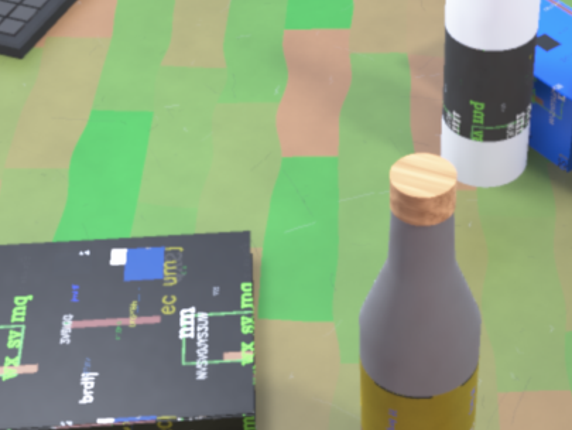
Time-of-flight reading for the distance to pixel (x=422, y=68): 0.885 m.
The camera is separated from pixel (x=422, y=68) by 0.885 m.
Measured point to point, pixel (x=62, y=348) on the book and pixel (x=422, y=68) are 0.309 m apart.
